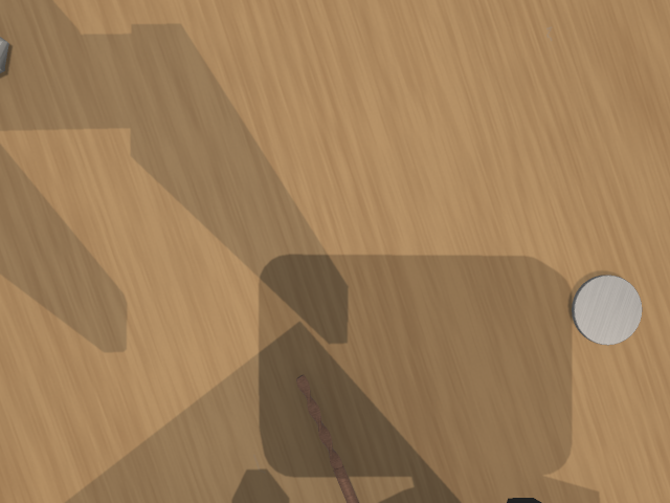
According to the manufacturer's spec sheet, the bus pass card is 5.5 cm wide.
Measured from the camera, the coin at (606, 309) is 19.3 cm away.
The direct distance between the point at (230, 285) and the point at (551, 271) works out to 9.9 cm.
